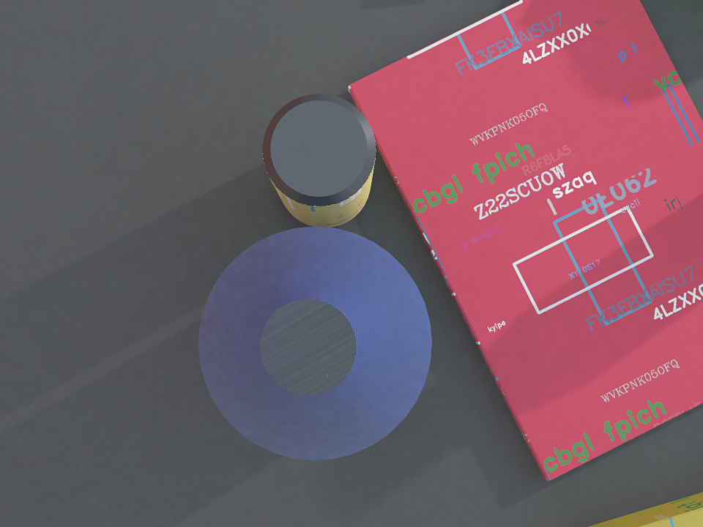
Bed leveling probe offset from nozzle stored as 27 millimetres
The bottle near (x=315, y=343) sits 366 millimetres from the camera.
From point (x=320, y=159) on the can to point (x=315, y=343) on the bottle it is 195 millimetres.
